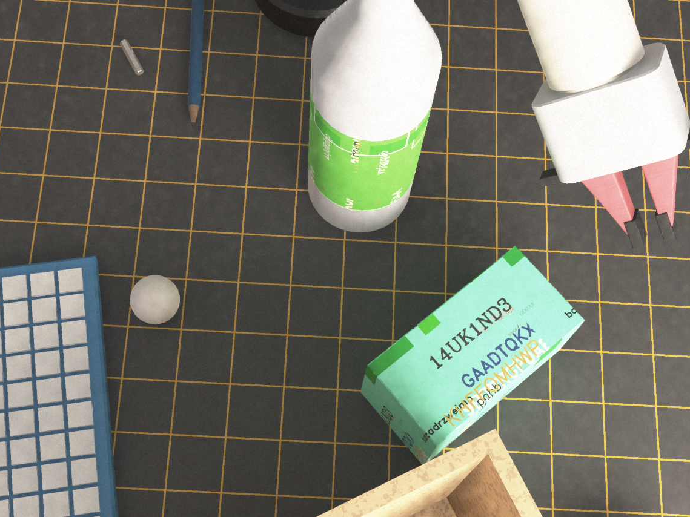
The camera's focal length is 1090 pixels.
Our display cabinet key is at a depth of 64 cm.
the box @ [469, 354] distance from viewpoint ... 68.9 cm
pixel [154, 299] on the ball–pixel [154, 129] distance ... 14.9 cm
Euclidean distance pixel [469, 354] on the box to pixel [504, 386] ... 3 cm
